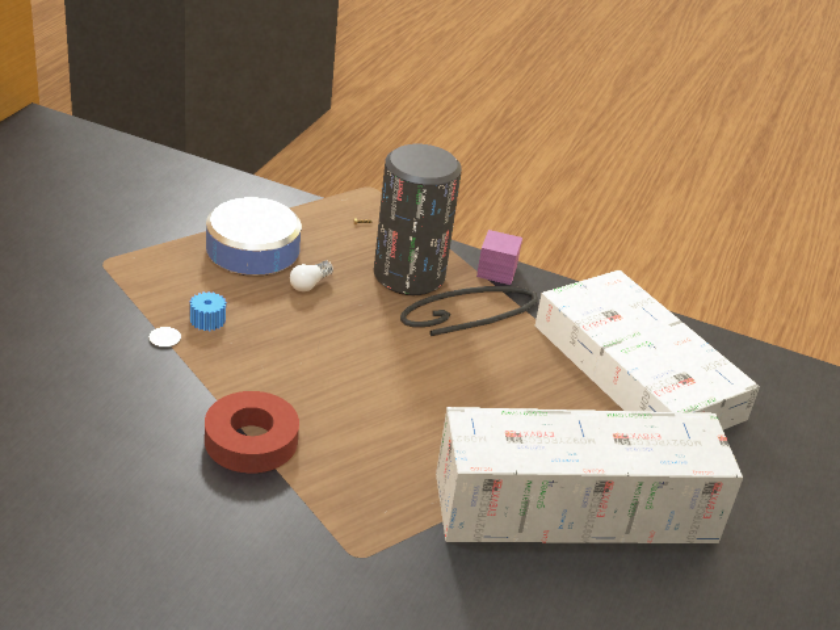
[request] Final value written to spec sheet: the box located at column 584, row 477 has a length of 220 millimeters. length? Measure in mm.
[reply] That's given as 220 mm.
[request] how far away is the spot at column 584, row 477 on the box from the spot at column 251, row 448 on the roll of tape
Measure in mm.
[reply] 247 mm
